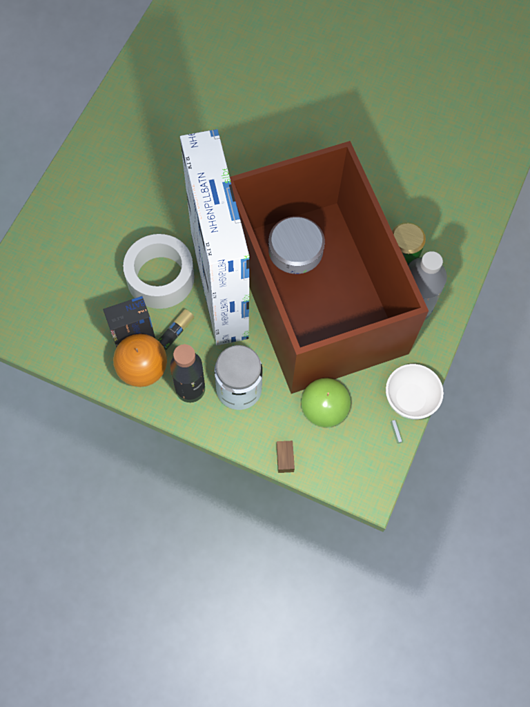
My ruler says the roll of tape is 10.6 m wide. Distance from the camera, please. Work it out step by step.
10.6 m can't be right, so I'll go by the picture.
True size ≈ 10.6 cm
Endpoints: (126, 279), (192, 263)
Size in the image = sqrt((192 - 126)^2 + (279 - 263)^2) = 68 px
Focal length ≈ 910 px
Distance = focal length * true size / size in the image = 910 * 10.6 / 68 = 141.9 cm
